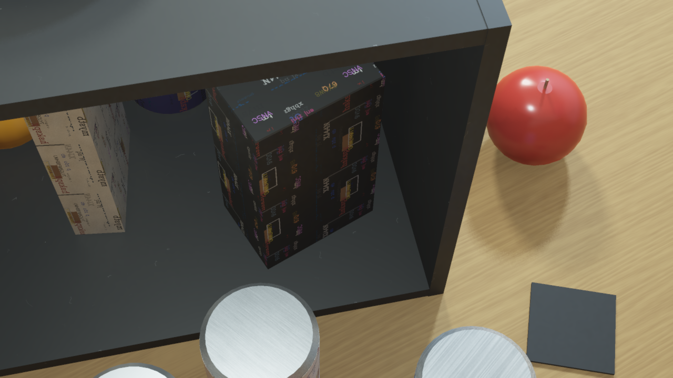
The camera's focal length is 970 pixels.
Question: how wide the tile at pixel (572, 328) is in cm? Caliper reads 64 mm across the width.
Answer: 6.4

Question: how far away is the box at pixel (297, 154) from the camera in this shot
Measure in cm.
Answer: 62.5

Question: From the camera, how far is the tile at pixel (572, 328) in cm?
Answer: 72

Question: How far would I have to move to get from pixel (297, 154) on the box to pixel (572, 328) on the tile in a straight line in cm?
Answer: 25.4

